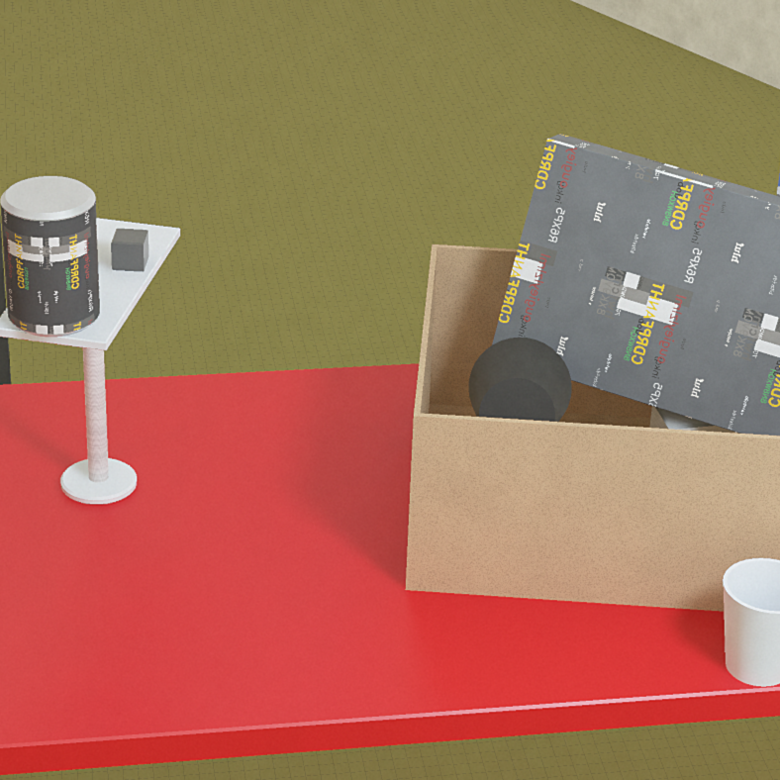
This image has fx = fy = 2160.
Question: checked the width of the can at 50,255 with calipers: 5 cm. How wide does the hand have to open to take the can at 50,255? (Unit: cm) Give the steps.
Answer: True span ≈ 5.0 cm (your figure)
There's nothing to calculate: the width is 5.0 cm.
